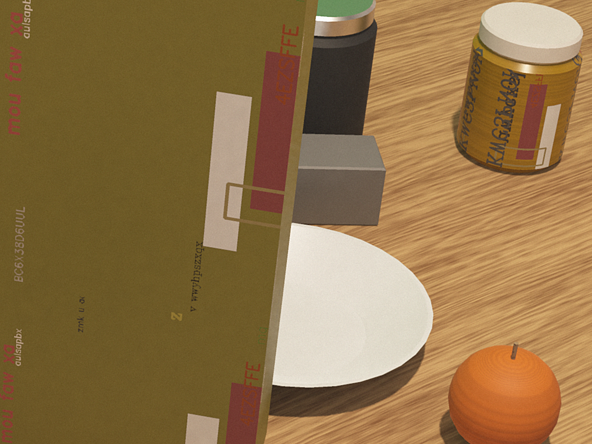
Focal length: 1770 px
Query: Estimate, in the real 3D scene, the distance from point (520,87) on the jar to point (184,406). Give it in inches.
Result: 16.5 inches
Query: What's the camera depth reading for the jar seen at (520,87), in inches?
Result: 47.4 inches
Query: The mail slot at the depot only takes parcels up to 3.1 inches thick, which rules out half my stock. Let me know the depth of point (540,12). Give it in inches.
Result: 48.6 inches
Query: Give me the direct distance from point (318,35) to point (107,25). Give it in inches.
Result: 15.6 inches
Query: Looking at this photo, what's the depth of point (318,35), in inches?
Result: 46.1 inches
